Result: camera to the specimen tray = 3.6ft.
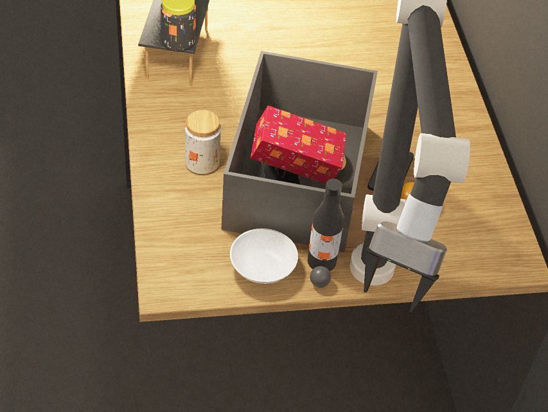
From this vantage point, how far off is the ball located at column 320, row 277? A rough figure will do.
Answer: 7ft
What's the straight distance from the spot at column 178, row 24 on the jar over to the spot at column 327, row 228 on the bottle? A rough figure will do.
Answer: 2ft
